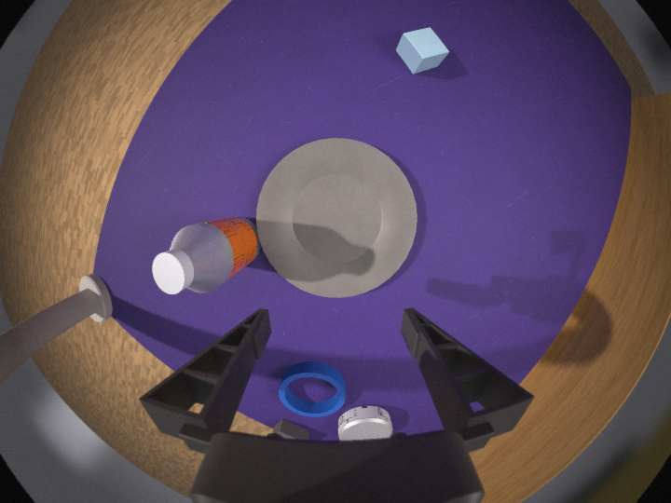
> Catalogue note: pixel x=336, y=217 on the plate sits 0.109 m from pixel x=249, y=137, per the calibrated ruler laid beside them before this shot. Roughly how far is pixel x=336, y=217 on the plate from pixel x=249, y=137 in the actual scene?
0.109 m, going by the figure you gave.
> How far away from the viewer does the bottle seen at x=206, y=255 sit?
0.128 m.
